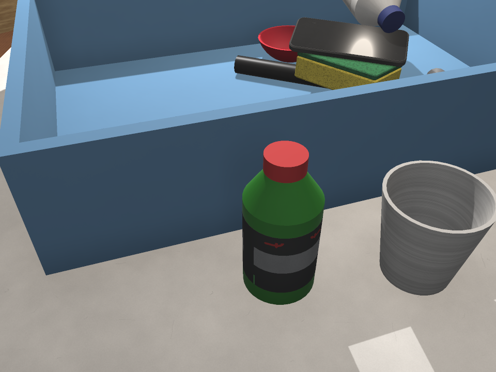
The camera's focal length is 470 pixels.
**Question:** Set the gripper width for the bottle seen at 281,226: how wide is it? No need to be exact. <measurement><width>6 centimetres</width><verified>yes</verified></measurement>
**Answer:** I'll go with the given 6 centimetres.

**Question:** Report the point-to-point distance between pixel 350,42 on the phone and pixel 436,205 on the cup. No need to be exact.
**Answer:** It comes to 29 centimetres.

